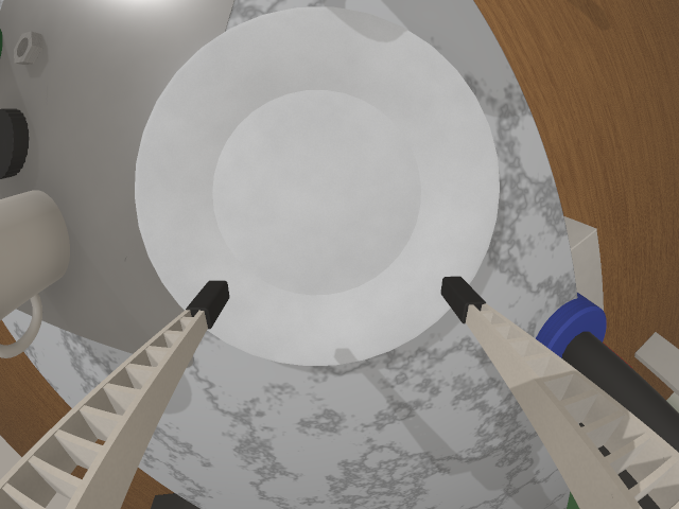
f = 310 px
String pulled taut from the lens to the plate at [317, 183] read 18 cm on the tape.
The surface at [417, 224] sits 19.2 cm from the camera.
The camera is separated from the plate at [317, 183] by 18 cm.
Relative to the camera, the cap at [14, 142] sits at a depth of 13.3 cm.
